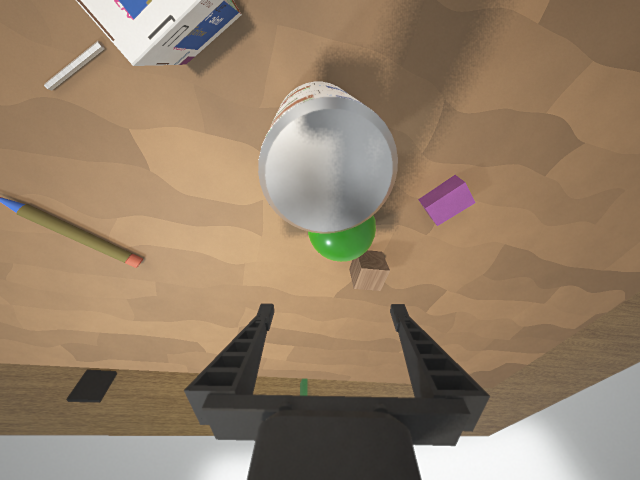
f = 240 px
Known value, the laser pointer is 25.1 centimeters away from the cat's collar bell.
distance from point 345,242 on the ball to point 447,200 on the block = 12 centimeters
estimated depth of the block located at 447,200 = 24.1 centimeters
